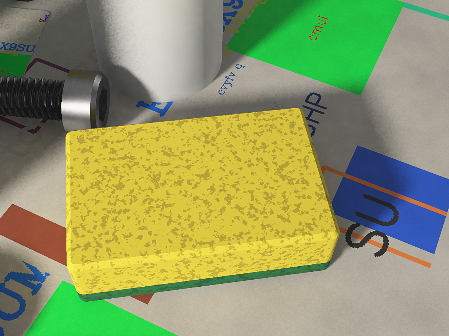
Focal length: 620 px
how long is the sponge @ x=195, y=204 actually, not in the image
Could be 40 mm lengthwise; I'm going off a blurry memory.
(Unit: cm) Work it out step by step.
Distance ≈ 24.7 cm
Edges: (66, 217), (325, 183)
Size in the image = sqrt((325 - 66)^2 + (217 - 183)^2) = 261 px
Physical size = distance * size in the image / focal length = 24.7 * 261 / 620 = 10.4 cm
